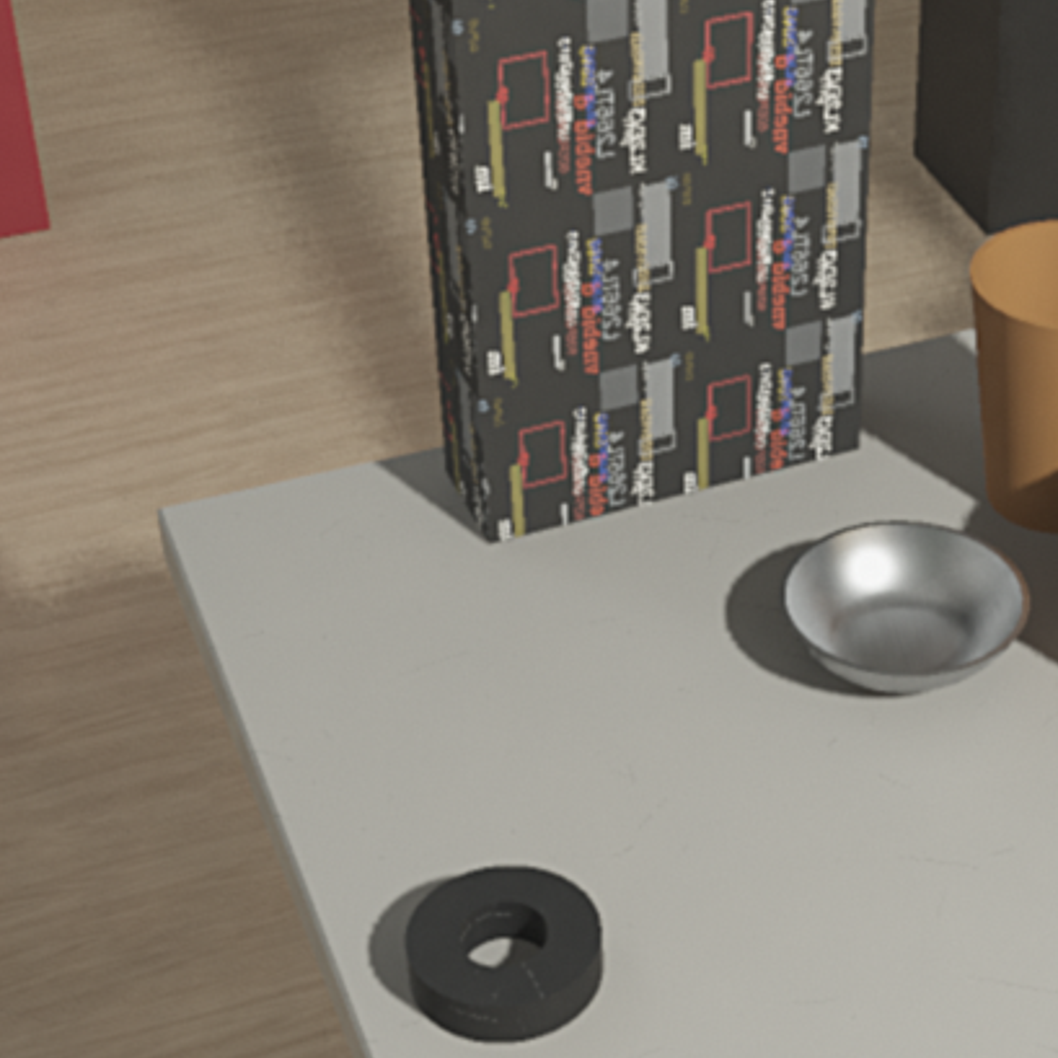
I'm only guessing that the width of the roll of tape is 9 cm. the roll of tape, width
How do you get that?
Distance from the camera ≈ 95.2 cm
Opposite edges: (407, 954), (601, 954)
Span in the image = 601 - 407 = 194 px
Focal length ≈ 2690 px
Physical span = distance from the camera * span in the image / focal length = 95.2 * 194 / 2690 = 6.9 cm
